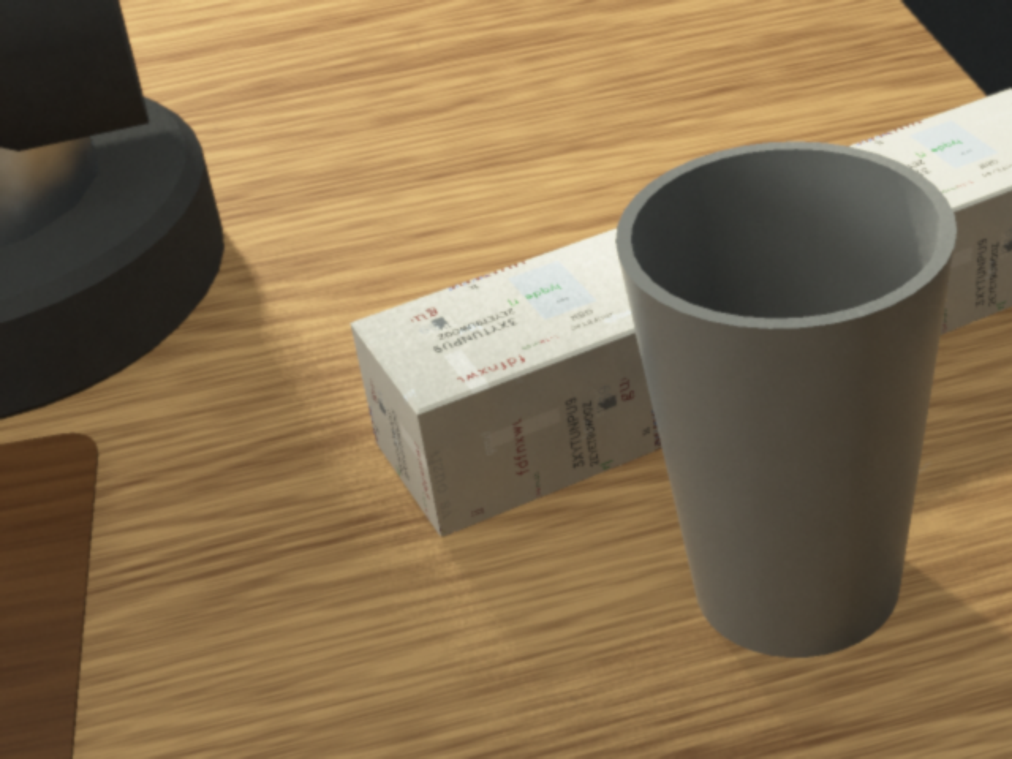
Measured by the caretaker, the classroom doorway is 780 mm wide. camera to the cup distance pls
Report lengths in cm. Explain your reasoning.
Real span ≈ 5.6 cm
Edges: (646, 375), (926, 419)
Apparent span = √((926 - 646)² + (419 - 375)²) = 283 px
Focal length ≈ 1820 px
Distance from the camera = focal length · real span / apparent span = 1820 · 5.6 / 283 = 36.0 cm
